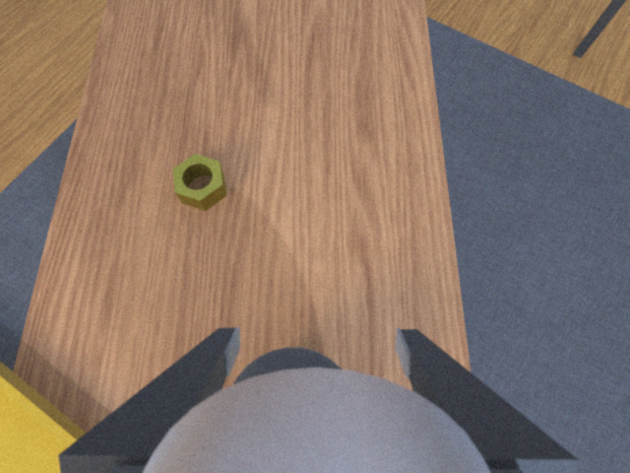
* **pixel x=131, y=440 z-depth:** 98 mm.
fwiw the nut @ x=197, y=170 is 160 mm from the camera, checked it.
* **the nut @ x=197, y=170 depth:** 160 mm.
